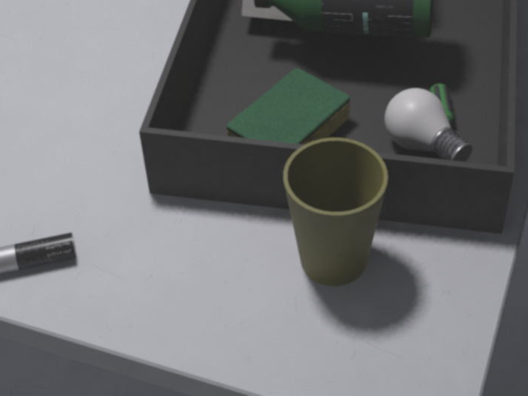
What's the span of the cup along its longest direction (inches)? 4.5
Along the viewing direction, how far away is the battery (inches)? 31.8
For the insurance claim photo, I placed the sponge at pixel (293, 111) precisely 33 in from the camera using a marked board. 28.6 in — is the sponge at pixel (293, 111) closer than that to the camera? nope
